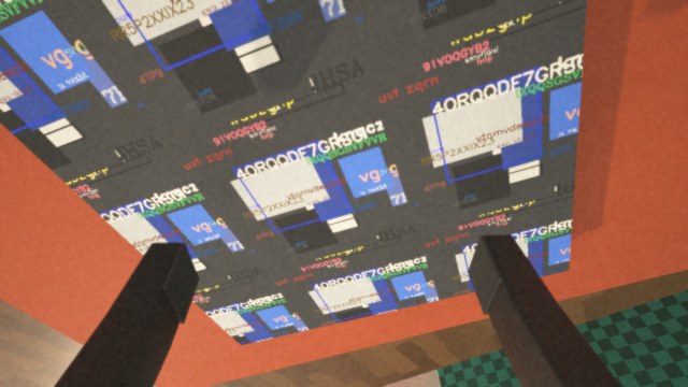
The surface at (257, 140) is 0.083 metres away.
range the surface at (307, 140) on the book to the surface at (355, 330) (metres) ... 0.098
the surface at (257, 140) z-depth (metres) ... 0.083
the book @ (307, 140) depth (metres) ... 0.083
